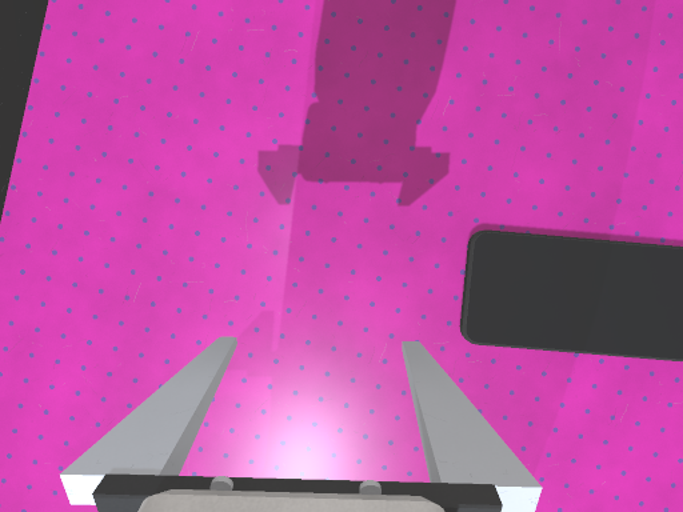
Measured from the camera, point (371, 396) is 0.251 m away.
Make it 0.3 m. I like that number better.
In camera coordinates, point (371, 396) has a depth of 0.251 m.
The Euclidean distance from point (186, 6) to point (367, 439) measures 0.321 m.
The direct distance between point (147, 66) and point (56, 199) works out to 0.11 m.
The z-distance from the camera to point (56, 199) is 0.245 m.
